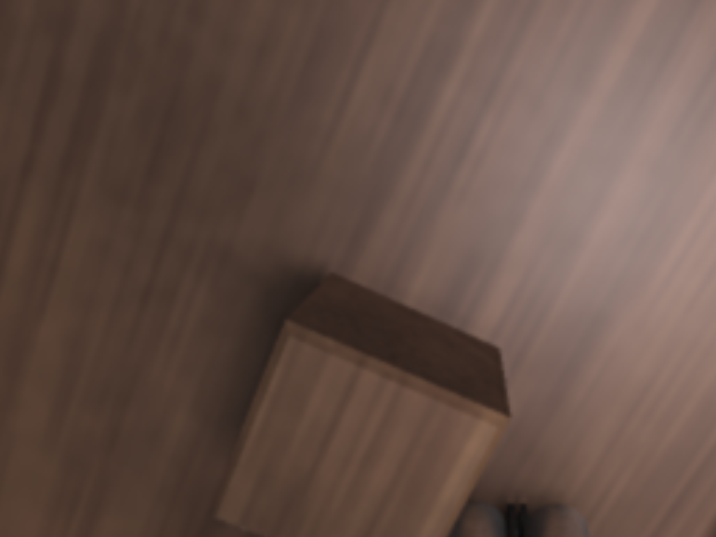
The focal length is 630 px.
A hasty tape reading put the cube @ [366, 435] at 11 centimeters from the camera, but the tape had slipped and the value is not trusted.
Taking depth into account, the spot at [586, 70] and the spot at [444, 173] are 2.6 centimeters apart.
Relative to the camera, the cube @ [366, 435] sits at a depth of 8 centimeters.
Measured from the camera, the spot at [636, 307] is 10 centimeters away.
